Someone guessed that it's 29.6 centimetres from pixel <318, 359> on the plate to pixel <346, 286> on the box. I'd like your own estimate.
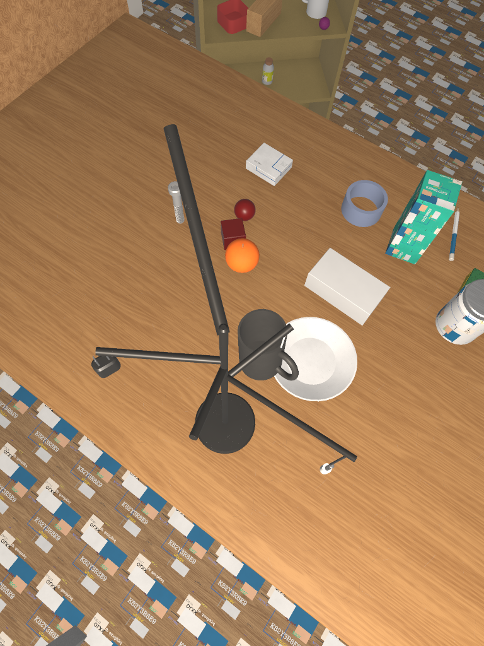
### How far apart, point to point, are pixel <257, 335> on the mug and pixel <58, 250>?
52.3 centimetres

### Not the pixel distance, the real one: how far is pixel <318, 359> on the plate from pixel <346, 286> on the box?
15.7 centimetres

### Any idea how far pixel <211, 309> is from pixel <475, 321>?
60.1 centimetres

